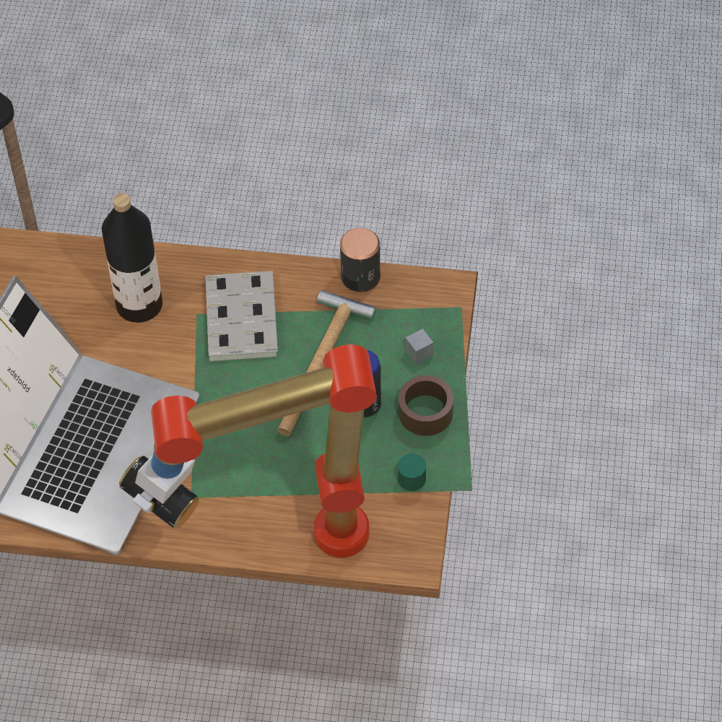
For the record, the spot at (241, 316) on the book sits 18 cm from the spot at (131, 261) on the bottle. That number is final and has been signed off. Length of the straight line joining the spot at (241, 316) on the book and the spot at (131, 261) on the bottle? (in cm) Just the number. 18
